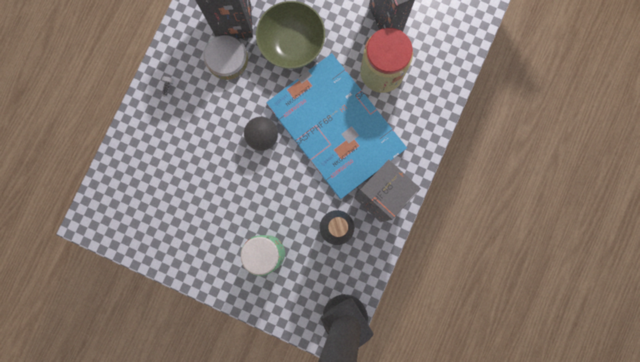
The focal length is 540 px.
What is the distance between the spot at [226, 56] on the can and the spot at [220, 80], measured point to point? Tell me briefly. About 54 millimetres, straight-line.
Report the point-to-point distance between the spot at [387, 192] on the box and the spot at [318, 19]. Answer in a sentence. It comes to 397 millimetres.
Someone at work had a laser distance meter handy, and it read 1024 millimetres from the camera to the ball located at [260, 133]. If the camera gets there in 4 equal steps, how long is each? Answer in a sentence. It works out to 256 millimetres.
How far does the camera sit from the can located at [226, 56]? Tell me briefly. Depth: 1071 millimetres.
